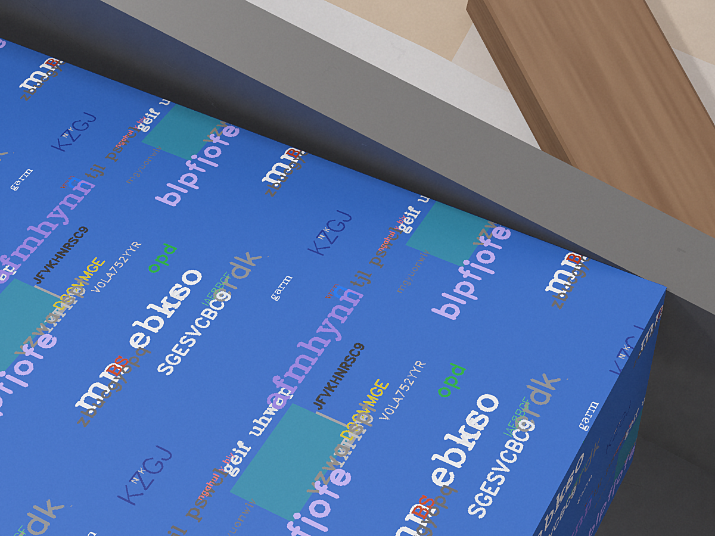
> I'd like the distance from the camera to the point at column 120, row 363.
approximately 0.219 meters
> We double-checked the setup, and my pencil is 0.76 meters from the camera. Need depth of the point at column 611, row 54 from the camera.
approximately 0.385 meters
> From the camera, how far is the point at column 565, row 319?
approximately 0.221 meters
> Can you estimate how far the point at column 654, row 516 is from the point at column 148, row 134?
approximately 0.201 meters
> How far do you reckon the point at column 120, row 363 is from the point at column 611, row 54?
approximately 0.212 meters
